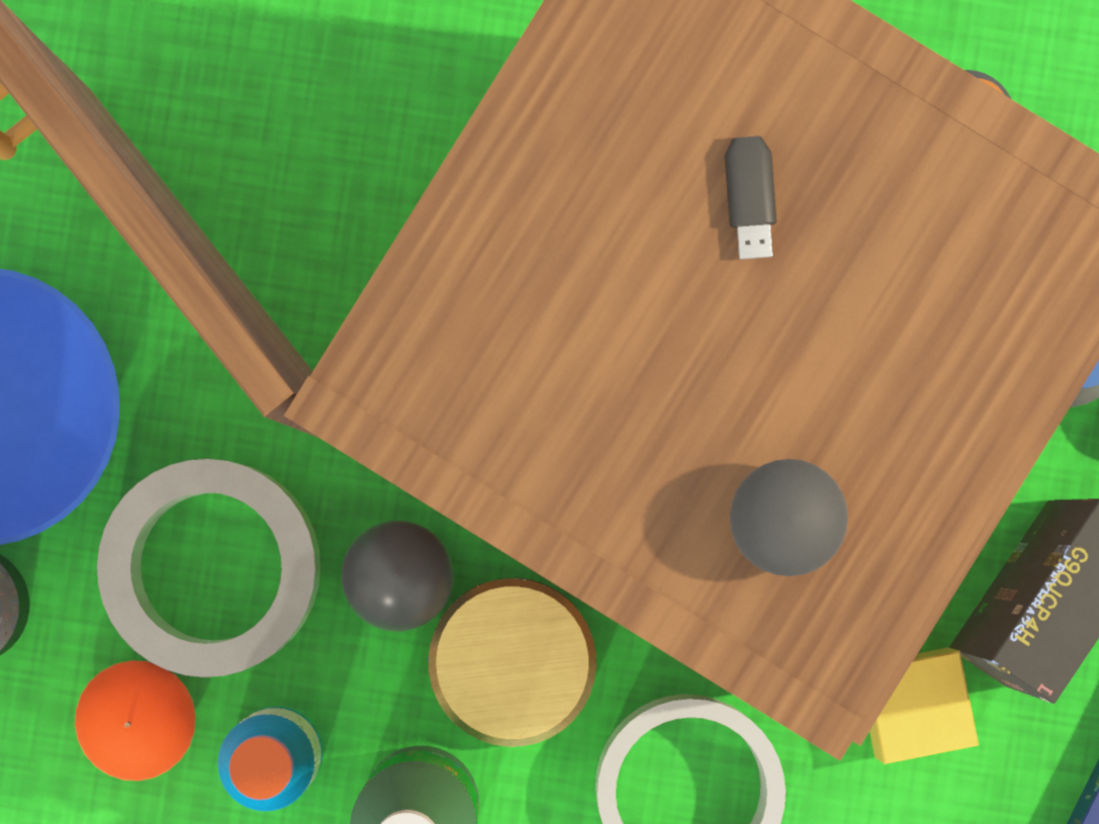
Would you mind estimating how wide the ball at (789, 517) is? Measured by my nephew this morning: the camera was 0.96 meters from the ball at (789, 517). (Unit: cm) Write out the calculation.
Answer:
Depth ≈ 96.0 cm (given)
Opposite edges: (747, 476), (830, 558)
Size in the image = √((830 - 747)² + (558 - 476)²) = 117 px
Focal length ≈ 3460 px
Physical size = depth · size in the image / focal length = 96.0 · 117 / 3460 = 3.2 cm
